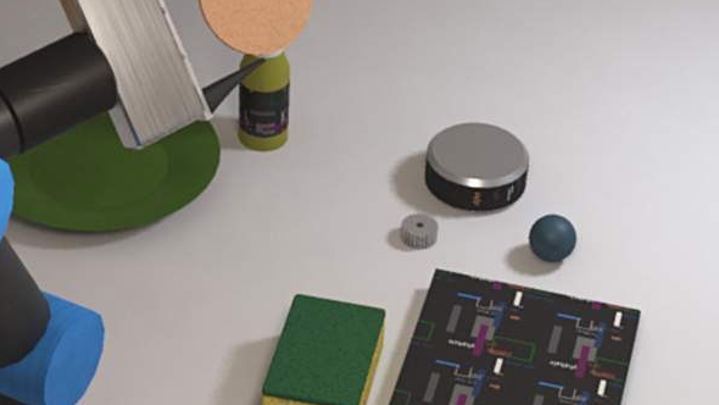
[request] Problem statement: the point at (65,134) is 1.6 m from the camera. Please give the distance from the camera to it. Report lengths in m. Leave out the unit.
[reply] 1.6
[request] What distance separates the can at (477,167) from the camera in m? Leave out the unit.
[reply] 1.55
